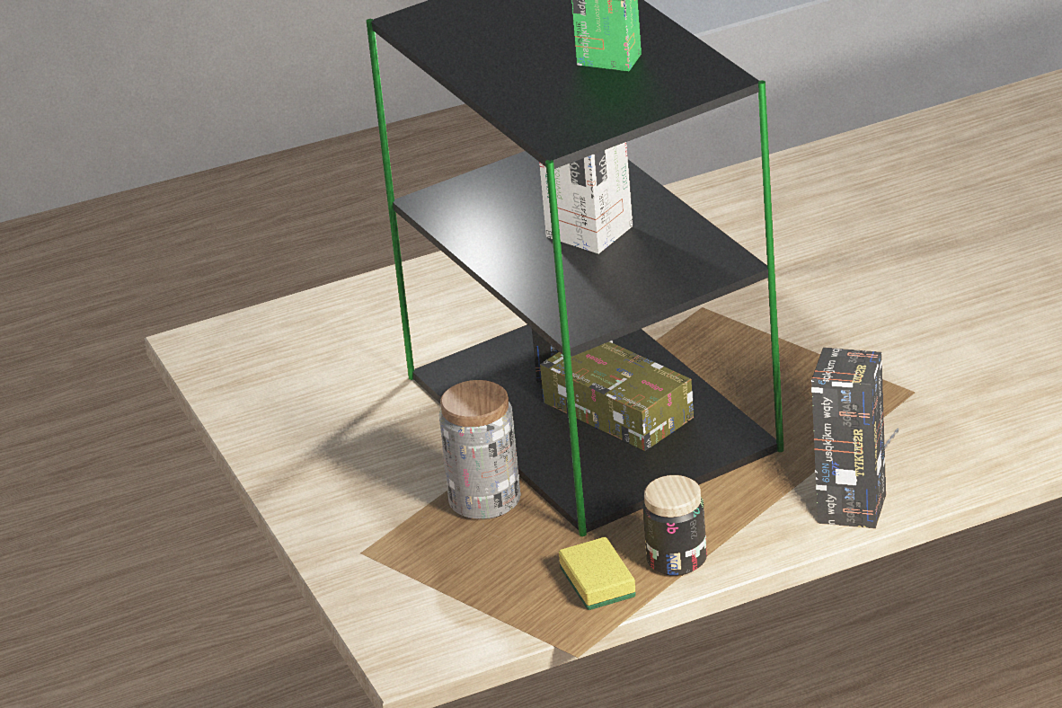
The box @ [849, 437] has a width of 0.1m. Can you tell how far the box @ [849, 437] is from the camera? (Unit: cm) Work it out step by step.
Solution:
Real size ≈ 10.0 cm (from the question)
Opposite edges: (814, 438), (883, 436)
Apparent size = √((883 − 814)² + (438 − 436)²) = 69 px
Focal length ≈ 3680 px
Distance = focal length × real size ÷ apparent size = 3680 × 10.0 ÷ 69 = 533.3 cm
